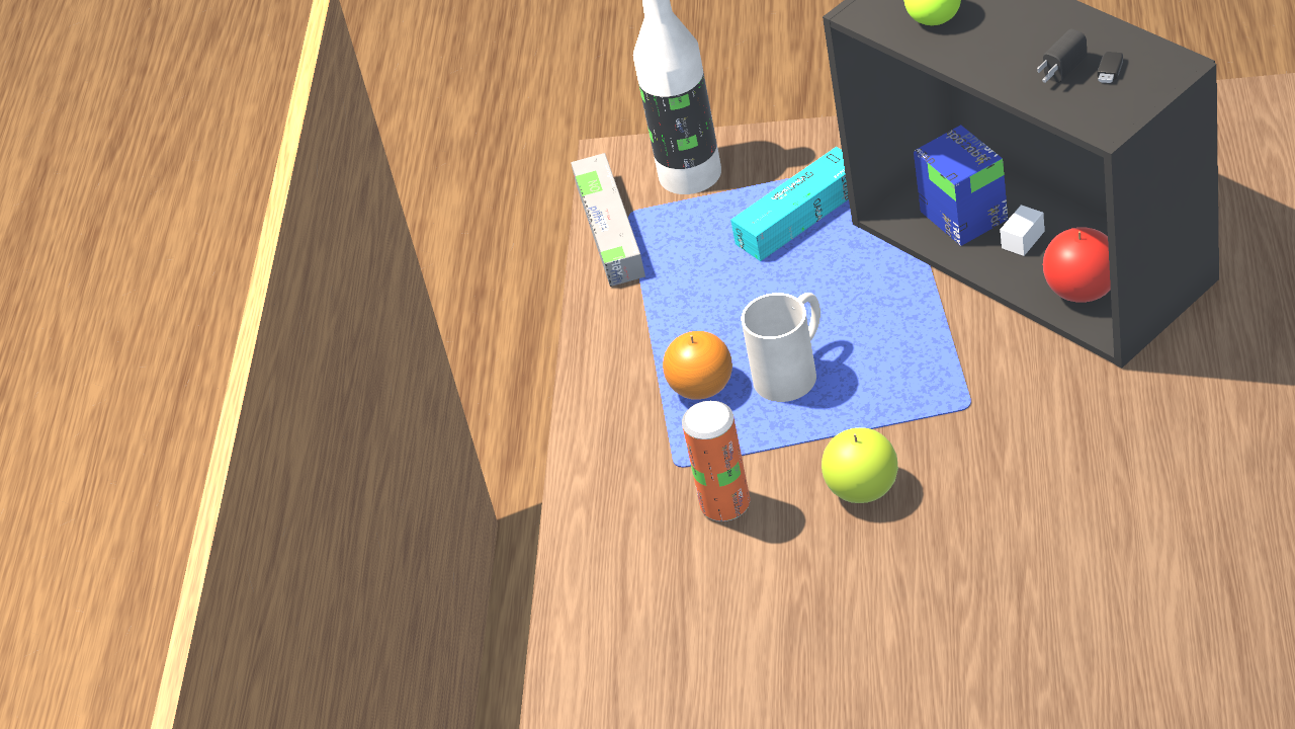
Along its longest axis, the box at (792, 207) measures 15 centimetres.
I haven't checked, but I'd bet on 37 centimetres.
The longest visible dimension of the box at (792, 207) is 15 centimetres.
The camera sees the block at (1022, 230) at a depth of 291 centimetres.
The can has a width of 5 centimetres.
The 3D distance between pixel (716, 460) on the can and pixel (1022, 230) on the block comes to 49 centimetres.
